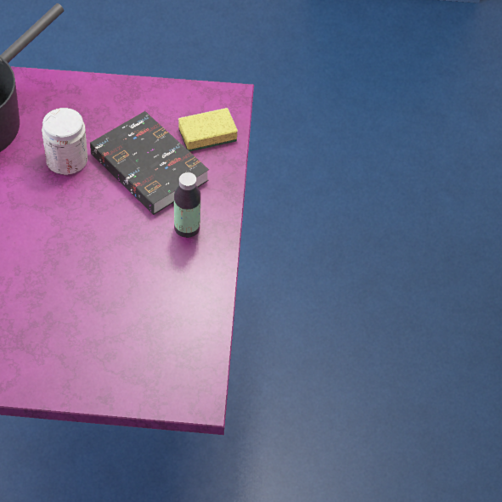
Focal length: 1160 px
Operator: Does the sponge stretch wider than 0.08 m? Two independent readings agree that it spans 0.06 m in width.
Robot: nope
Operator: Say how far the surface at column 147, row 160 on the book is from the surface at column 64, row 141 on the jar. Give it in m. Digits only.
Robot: 0.14
